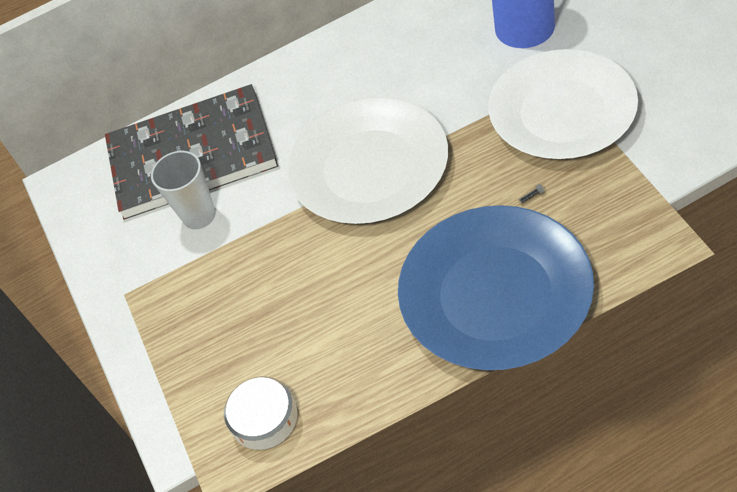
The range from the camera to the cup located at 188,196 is 4.5 ft.
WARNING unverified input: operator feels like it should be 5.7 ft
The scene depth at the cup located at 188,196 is 4.5 ft.
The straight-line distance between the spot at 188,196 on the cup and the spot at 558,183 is 1.6 ft.
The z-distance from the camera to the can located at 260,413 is 4 ft.
